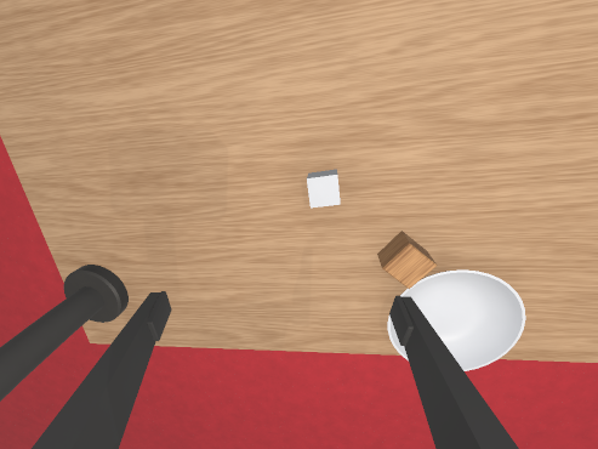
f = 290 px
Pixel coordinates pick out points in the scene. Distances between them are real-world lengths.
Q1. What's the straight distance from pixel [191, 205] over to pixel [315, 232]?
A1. 158 millimeters.

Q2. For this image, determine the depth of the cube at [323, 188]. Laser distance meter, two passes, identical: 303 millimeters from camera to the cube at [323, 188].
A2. 303 millimeters.

